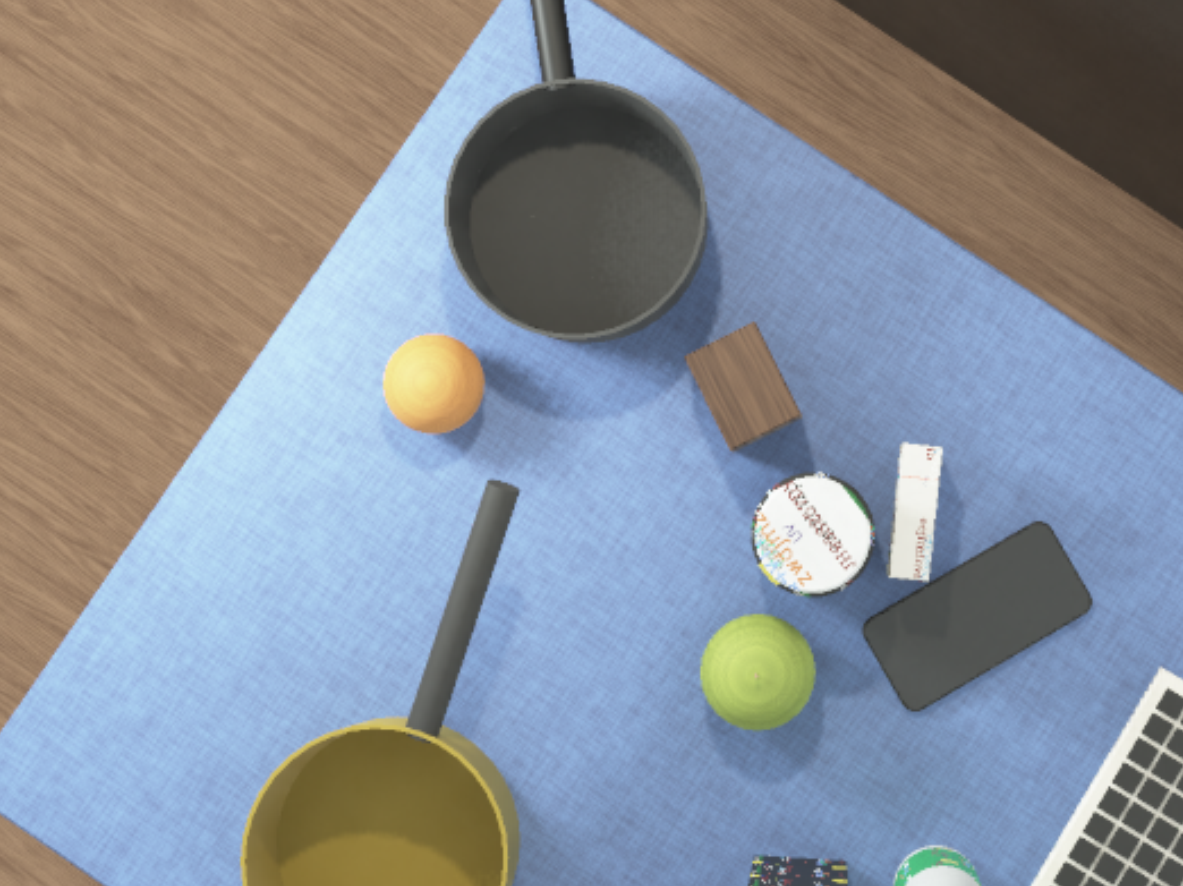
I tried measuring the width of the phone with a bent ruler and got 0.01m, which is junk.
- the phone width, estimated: 0.07m.
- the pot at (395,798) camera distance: 1.9m.
